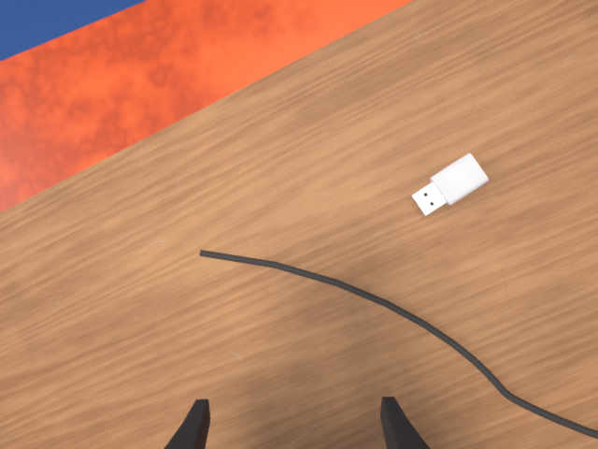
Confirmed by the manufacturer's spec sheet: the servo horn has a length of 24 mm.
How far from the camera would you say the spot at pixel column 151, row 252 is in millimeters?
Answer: 247 mm.
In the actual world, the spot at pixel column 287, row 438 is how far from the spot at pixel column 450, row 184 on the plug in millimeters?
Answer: 150 mm.
